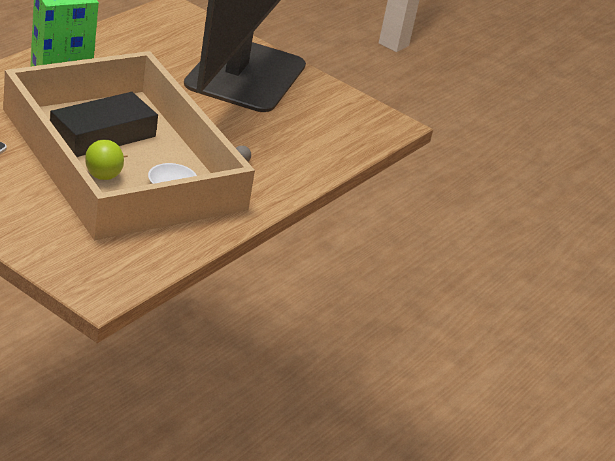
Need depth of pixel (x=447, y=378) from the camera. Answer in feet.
10 feet

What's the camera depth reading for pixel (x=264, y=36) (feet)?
14 feet

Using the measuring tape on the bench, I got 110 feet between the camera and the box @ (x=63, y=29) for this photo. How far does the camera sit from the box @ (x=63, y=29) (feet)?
I think there's been a mix-up: it looks like 8 feet, not 110 feet.

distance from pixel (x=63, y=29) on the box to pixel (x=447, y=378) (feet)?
4 feet

